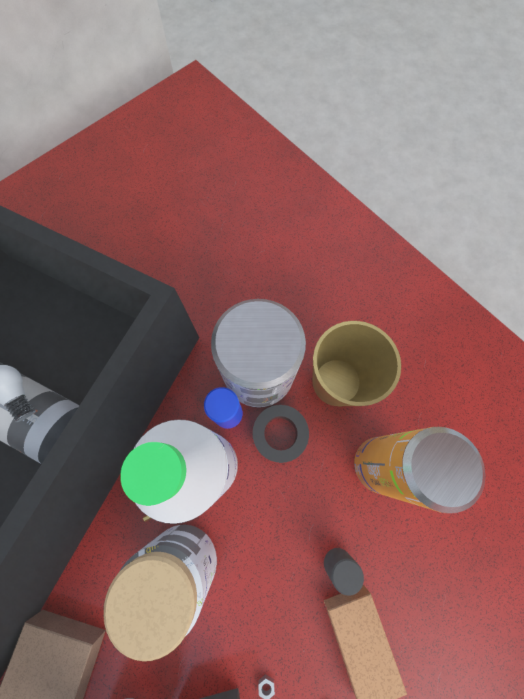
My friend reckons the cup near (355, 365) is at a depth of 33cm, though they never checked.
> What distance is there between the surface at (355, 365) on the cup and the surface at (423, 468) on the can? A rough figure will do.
16cm
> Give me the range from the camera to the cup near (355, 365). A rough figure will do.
38cm
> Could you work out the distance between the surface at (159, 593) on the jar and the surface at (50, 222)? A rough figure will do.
42cm
